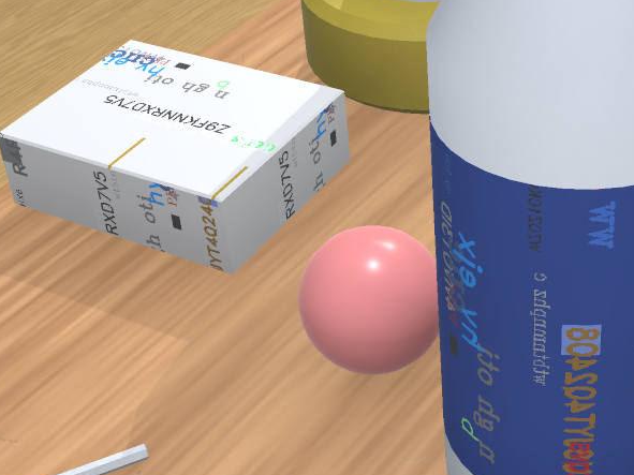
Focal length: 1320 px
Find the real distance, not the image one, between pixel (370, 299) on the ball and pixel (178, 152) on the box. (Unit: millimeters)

approx. 101 millimetres

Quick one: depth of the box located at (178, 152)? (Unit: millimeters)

approx. 406 millimetres

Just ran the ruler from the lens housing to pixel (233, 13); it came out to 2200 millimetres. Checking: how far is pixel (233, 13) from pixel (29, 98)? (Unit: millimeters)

approx. 381 millimetres

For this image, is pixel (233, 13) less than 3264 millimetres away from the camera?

yes

